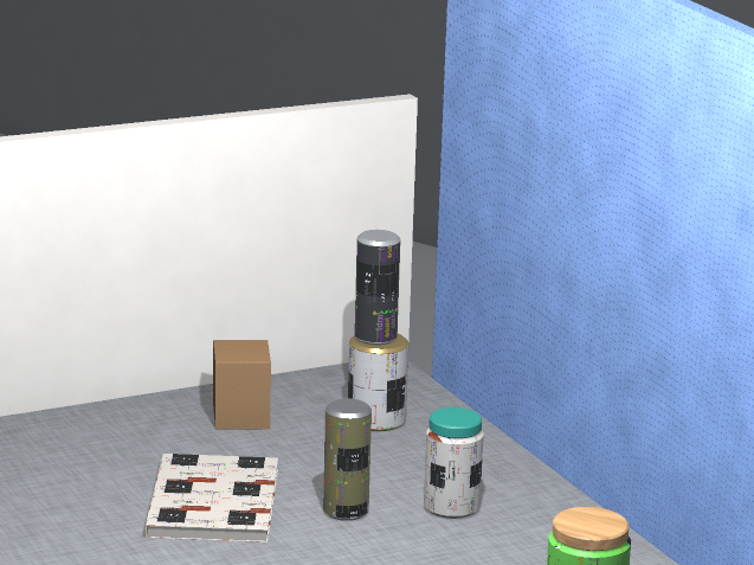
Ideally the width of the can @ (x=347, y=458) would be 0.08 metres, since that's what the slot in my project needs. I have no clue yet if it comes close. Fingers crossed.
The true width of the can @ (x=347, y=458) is 0.05 metres.
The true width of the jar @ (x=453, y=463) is 0.06 metres.
